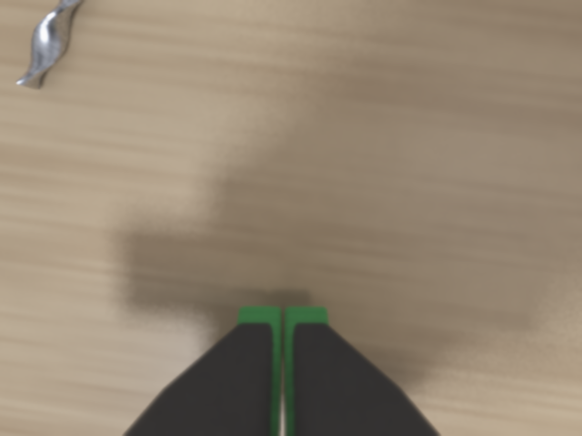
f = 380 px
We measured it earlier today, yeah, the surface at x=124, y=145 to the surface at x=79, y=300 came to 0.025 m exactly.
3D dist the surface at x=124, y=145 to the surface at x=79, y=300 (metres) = 0.025
